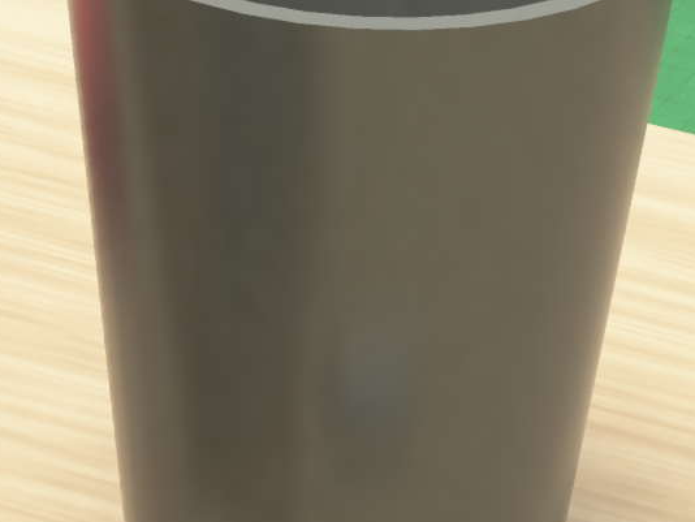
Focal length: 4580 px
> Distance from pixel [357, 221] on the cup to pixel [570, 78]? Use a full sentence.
Between pixel [357, 221] on the cup and pixel [570, 78], the distance is 2.6 cm.
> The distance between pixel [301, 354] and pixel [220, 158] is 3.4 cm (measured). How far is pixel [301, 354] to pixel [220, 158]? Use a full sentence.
In the real scene, pixel [301, 354] and pixel [220, 158] are separated by 3.4 cm, point to point.
